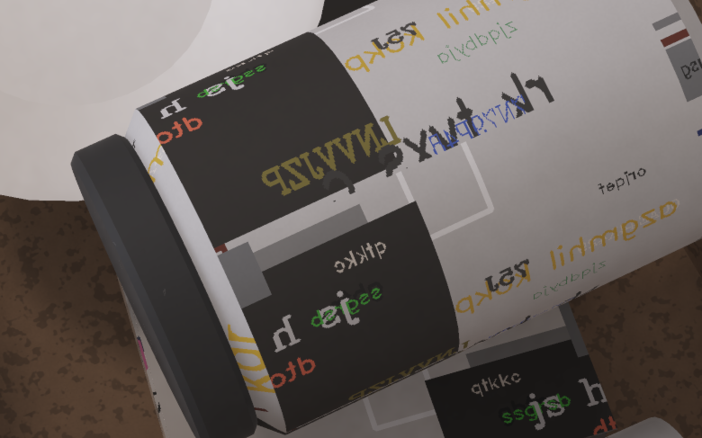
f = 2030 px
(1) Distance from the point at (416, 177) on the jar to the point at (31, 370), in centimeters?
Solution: 19.4 cm
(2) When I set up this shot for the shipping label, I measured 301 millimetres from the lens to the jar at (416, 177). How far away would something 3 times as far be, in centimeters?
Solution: 90.3 cm
